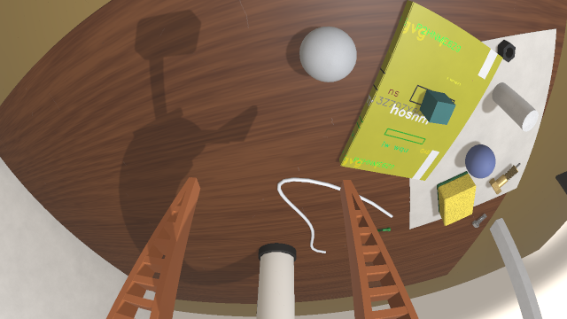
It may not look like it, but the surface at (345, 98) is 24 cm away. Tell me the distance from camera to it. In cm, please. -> 24 cm.
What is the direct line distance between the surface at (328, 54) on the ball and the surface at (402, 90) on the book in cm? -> 10 cm.
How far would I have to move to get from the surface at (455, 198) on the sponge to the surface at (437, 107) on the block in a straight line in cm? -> 18.2 cm.
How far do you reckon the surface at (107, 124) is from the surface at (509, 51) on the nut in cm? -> 49.7 cm.
